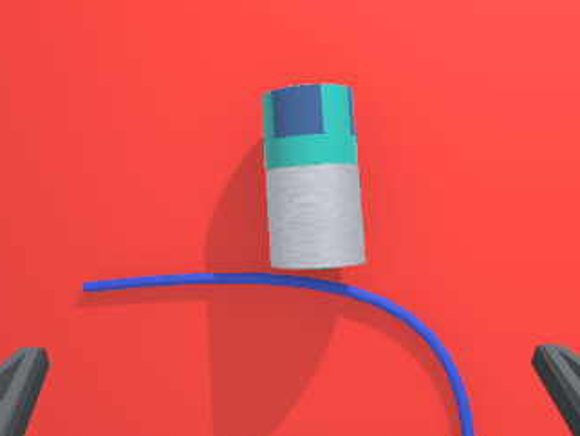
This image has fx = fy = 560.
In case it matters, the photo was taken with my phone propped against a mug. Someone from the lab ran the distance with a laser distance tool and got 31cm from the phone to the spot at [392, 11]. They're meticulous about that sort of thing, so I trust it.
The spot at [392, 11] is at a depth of 31cm.
